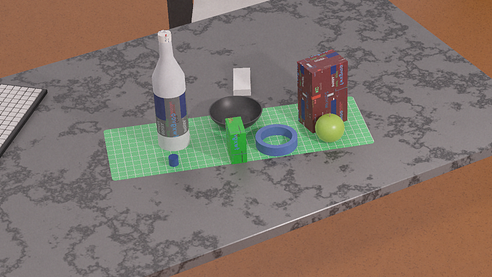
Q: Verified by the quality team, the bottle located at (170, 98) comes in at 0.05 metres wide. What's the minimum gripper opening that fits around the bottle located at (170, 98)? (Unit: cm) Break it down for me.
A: True size = 5.0 cm (your figure)
There's nothing to calculate: the width is 5.0 cm.
